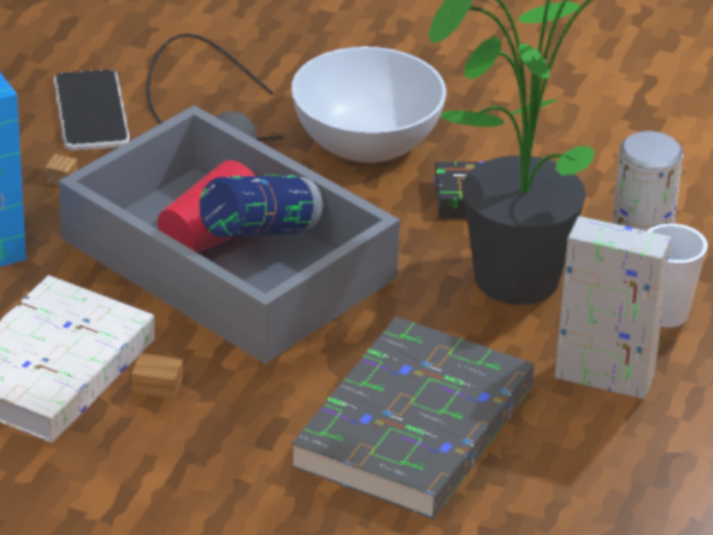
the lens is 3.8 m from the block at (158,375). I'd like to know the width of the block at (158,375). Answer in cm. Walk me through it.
Distance from the camera ≈ 380.0 cm, as given
Edges: (132, 372), (180, 379)
Apparent size = √((180 - 132)² + (379 - 372)²) = 49 px
Focal length ≈ 2770 px
Physical size = distance from the camera · apparent size / focal length = 380.0 · 49 / 2770 = 6.7 cm
